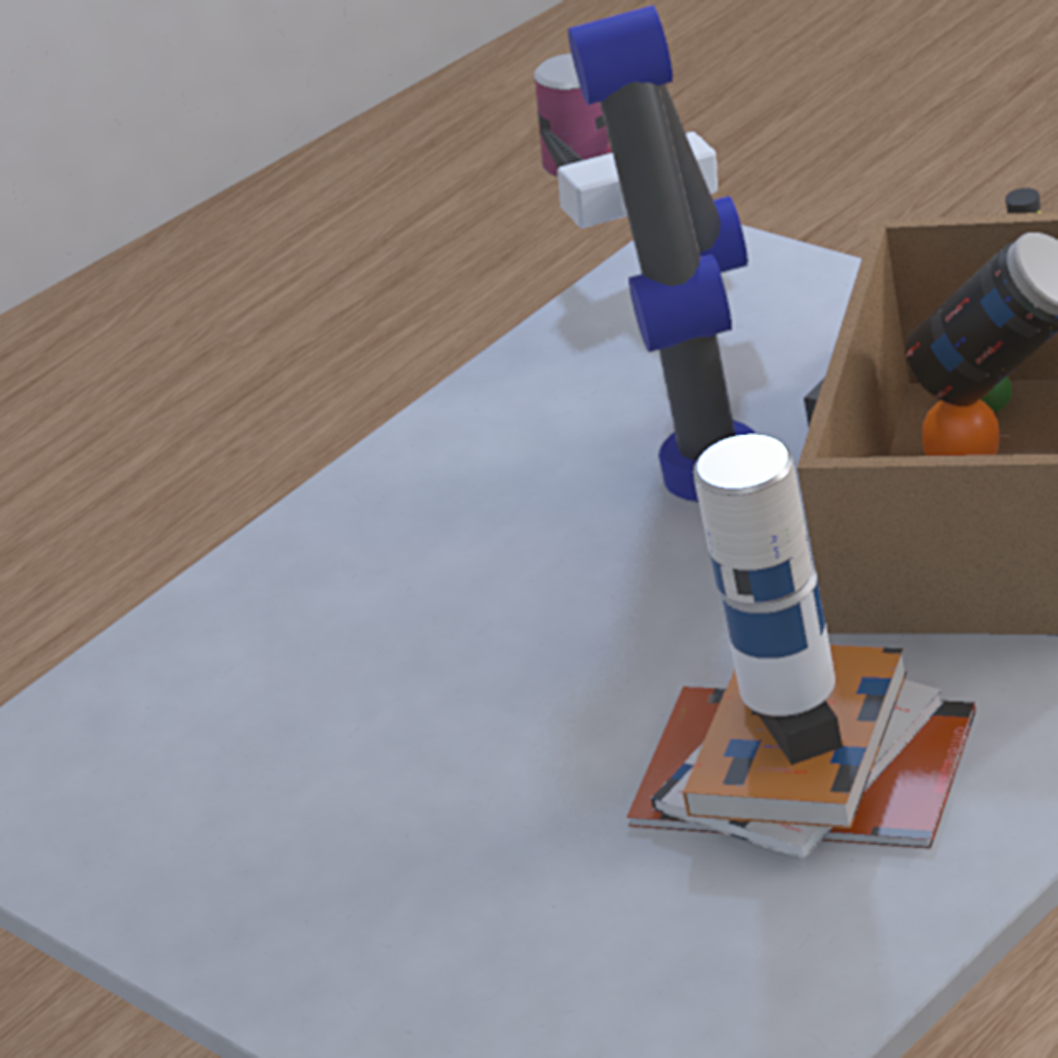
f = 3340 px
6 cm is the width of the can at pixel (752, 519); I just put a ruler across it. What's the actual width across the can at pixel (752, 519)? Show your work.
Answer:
Physical size: about 6.0 cm (given)
There's nothing to calculate: the width is 6.0 cm.
